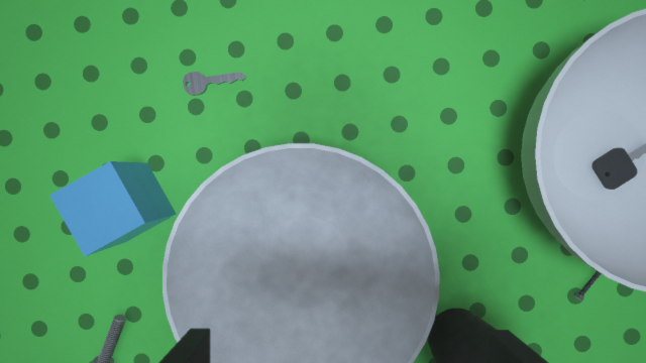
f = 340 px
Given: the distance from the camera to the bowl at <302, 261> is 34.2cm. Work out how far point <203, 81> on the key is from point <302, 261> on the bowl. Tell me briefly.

20.6cm

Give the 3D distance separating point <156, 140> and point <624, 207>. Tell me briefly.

Straight line: 47cm.

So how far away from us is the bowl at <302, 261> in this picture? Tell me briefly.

From what you told me, 34.2cm.

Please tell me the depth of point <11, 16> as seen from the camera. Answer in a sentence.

The depth is 34.4cm.

